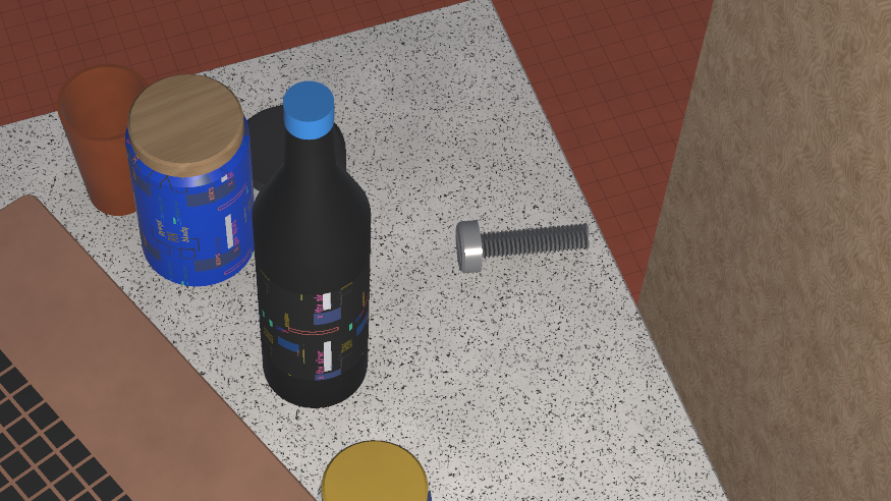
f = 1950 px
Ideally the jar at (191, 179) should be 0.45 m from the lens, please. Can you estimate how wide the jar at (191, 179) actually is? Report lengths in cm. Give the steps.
Distance ≈ 135.1 cm
Edge pixels: (132, 184), (252, 175)
Span in the image = √((252 - 132)² + (184 - 175)²) = 120 px
Actual span = distance × span in the image / focal length = 135.1 × 120 / 1950 = 8.3 cm
